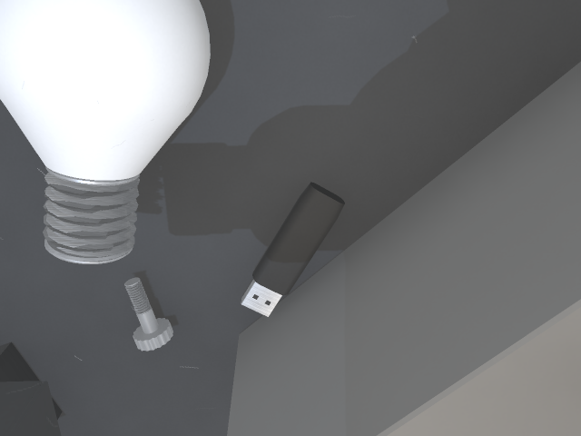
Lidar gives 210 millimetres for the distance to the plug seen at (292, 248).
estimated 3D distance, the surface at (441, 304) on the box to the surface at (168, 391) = 167 millimetres.
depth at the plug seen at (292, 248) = 210 millimetres.
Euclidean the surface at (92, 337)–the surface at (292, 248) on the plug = 114 millimetres.
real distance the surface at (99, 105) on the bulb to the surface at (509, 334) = 125 millimetres.
